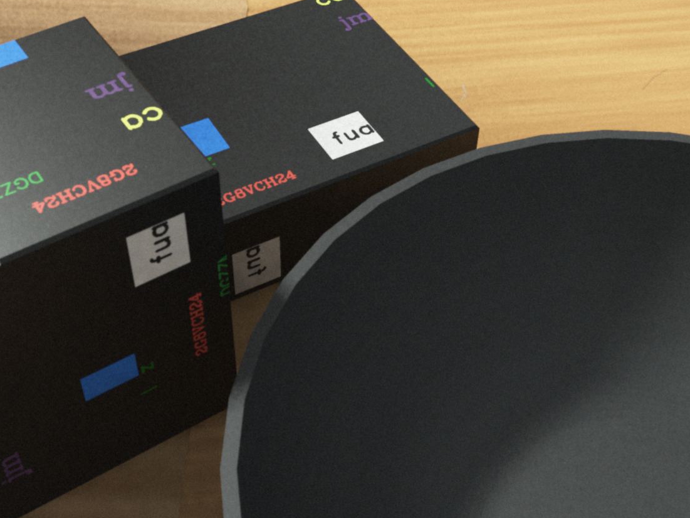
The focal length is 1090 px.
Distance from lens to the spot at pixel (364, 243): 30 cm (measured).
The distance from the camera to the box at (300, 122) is 36 cm.
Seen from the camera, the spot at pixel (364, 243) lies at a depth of 30 cm.
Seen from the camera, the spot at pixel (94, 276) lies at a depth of 26 cm.
